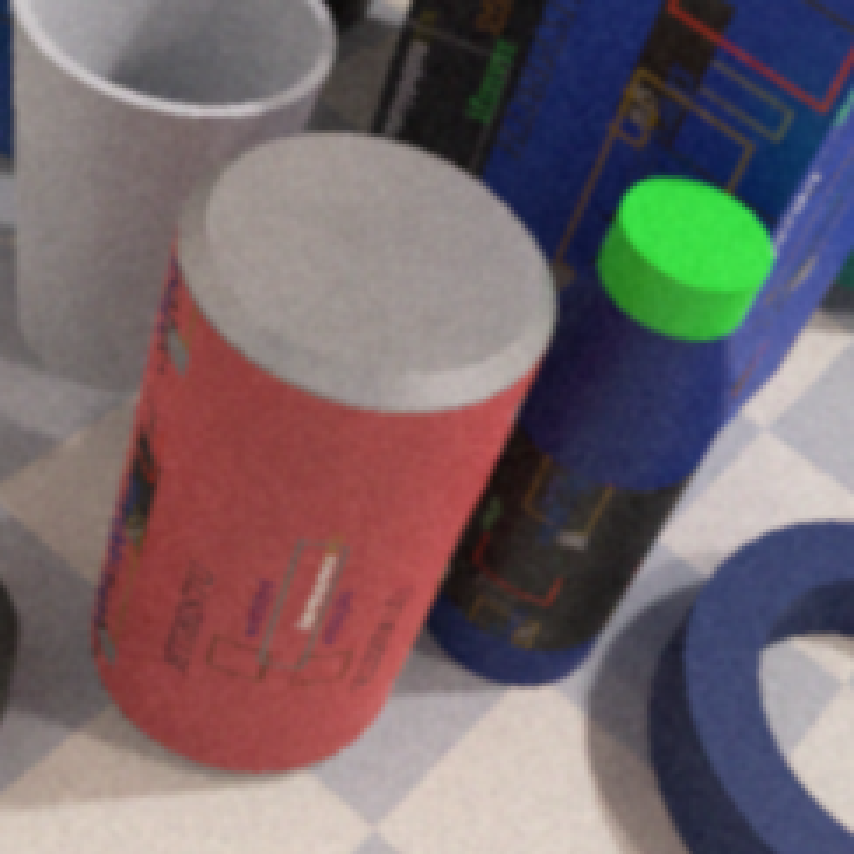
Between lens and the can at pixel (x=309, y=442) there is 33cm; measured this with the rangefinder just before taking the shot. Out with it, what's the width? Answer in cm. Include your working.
Distance ≈ 33.0 cm (from the question)
Edges: (134, 417), (476, 493)
Span in pixels = √((476 − 134)² + (493 − 417)²) = 350 px
Focal length ≈ 1740 px
Real span = distance × span in pixels ÷ focal length = 33.0 × 350 ÷ 1740 = 6.6 cm
